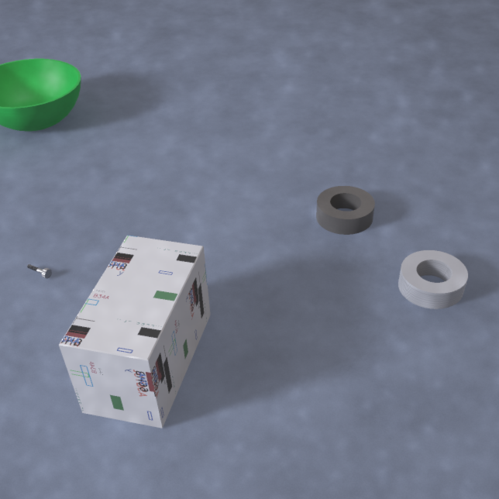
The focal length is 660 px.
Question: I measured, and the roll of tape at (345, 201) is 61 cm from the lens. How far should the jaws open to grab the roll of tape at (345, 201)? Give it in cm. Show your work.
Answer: Distance = 61.0 cm, as given
Opposite edges: (316, 210), (373, 210)
Size in pixels = 373 − 316 = 57 px
Real size = distance × size in pixels ÷ focal length = 61.0 × 57 ÷ 660 = 5.3 cm
